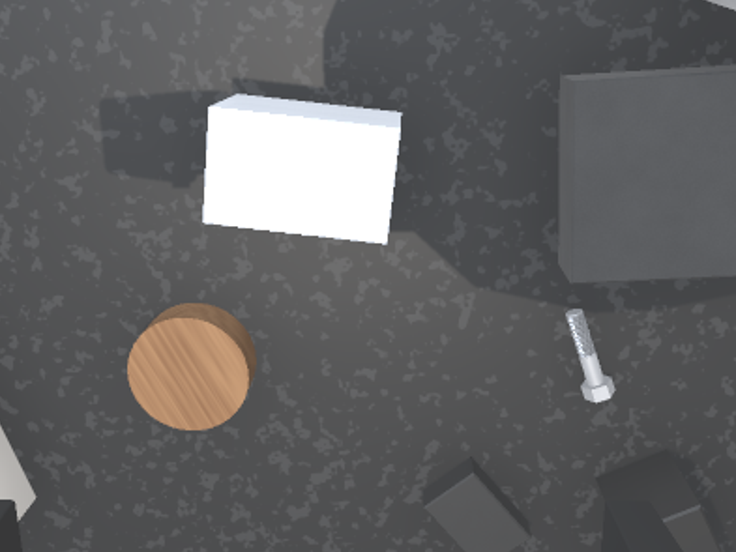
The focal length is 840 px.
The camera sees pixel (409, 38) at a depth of 357 millimetres.
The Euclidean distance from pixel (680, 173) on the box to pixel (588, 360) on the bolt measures 96 millimetres.
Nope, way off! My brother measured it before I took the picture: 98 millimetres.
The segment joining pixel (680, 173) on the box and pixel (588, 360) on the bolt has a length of 98 millimetres.
